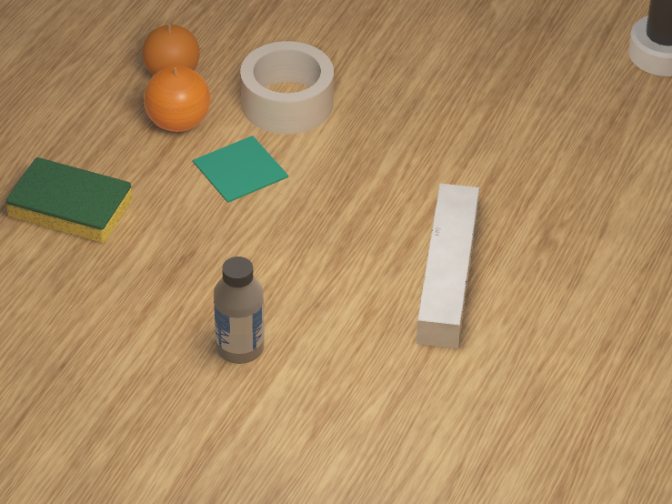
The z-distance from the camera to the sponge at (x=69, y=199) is 227 cm.
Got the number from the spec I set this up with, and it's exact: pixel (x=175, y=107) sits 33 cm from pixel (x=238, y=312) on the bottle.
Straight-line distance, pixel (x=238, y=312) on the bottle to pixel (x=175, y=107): 33 cm.
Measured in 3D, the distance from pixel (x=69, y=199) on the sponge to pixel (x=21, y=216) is 5 cm.
